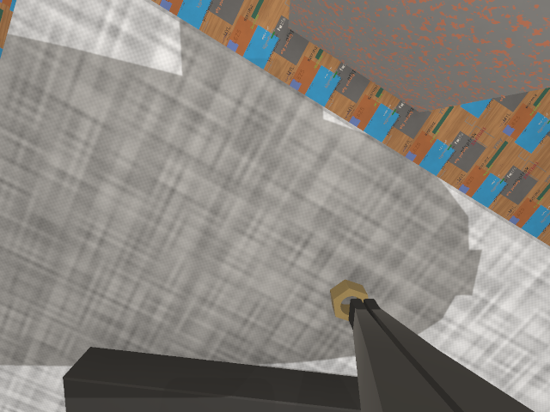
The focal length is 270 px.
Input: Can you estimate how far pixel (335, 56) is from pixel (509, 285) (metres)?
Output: ~0.883 m
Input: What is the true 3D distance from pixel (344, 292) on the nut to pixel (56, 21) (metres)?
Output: ~0.197 m
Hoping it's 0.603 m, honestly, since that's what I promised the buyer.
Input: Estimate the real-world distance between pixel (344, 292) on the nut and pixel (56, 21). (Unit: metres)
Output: ~0.197 m
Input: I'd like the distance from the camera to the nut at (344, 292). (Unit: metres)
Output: ~0.146 m
